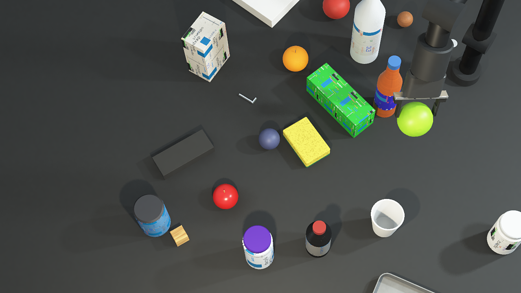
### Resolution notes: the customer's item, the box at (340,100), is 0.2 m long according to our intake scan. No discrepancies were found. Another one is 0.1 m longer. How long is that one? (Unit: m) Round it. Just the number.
0.3

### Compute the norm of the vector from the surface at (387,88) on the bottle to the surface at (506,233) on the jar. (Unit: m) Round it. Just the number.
0.4

